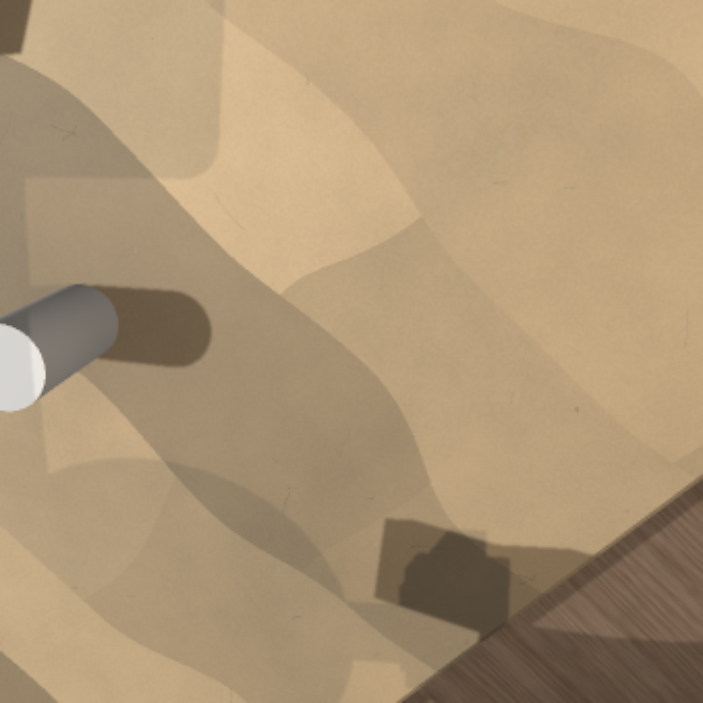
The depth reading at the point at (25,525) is 216 millimeters.
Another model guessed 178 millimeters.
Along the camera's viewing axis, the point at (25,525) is 216 millimeters out.
